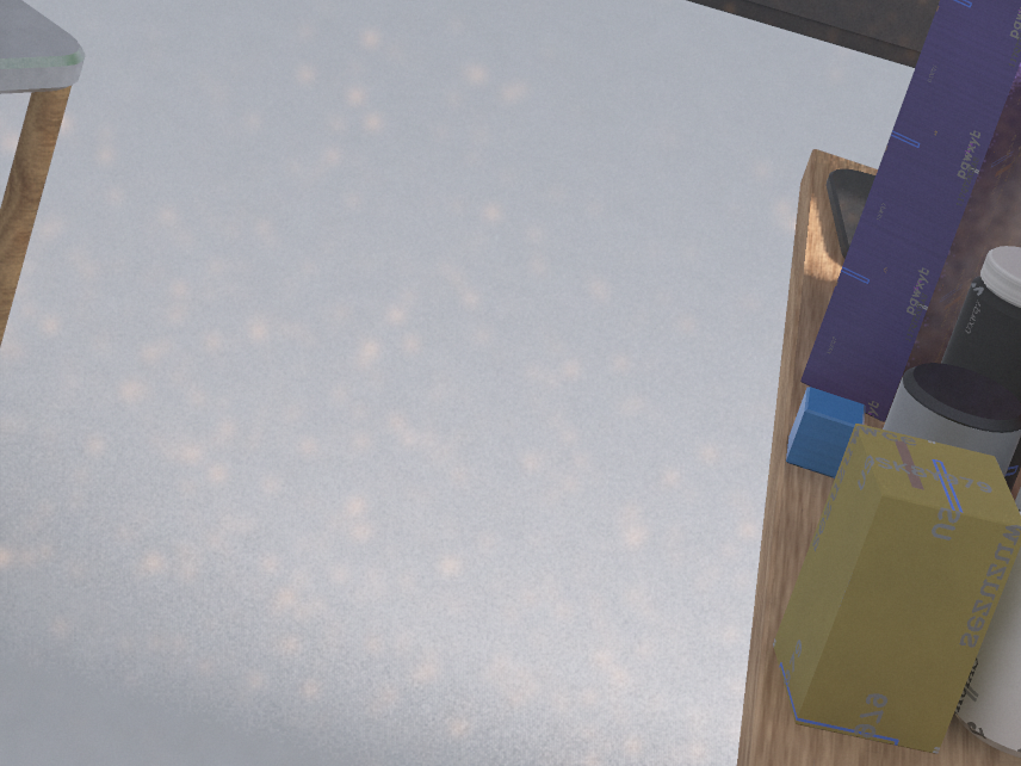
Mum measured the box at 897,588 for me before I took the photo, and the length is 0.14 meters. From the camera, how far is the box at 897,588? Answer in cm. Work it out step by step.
Physical span ≈ 14.0 cm (given)
Opposite edges: (844, 734), (952, 447)
Span in the image = sqrt((952 - 844)^2 + (734 - 447)^2) = 307 px
Focal length ≈ 3490 px
Depth = focal length * physical span / span in the image = 3490 * 14.0 / 307 = 159.2 cm
